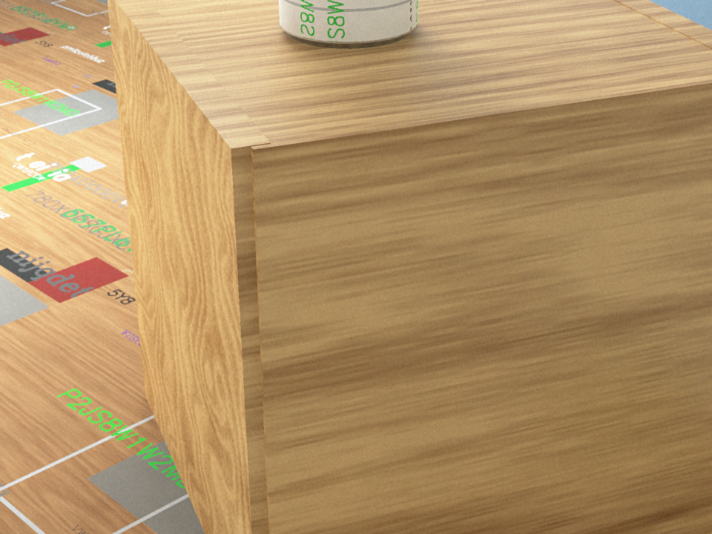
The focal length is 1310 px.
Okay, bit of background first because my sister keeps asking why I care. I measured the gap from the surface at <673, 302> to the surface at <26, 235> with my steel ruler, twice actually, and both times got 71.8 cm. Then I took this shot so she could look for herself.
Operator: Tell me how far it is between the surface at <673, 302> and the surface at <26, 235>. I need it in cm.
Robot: 71.8 cm
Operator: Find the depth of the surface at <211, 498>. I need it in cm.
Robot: 81.9 cm
